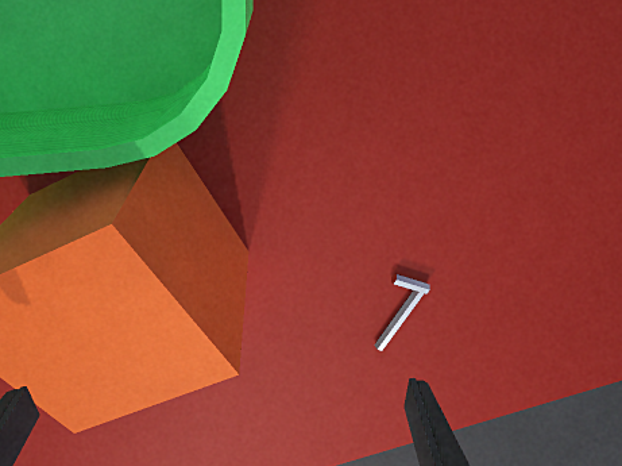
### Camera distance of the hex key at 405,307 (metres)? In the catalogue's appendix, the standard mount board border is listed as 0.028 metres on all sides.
~0.179 metres.

